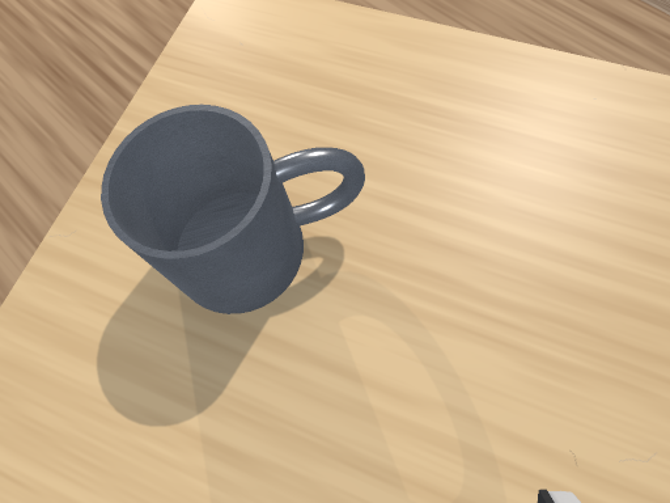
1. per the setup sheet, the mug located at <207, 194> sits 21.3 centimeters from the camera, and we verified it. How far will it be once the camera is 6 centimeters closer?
15.3 centimeters
